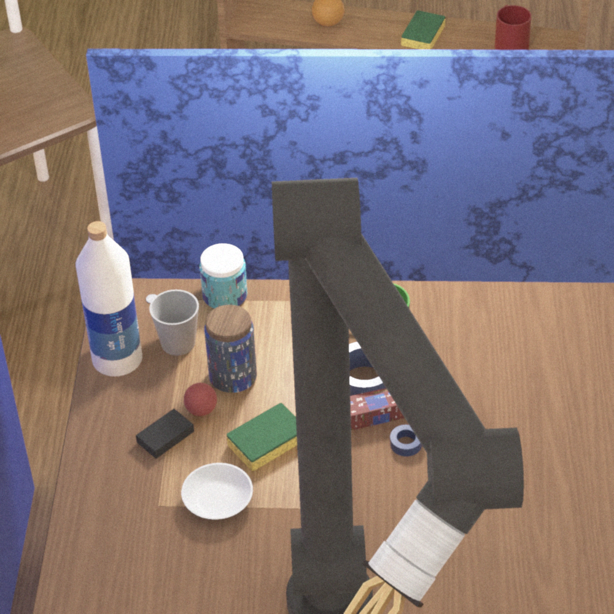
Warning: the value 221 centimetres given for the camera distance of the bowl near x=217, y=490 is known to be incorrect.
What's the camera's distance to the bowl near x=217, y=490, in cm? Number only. 277
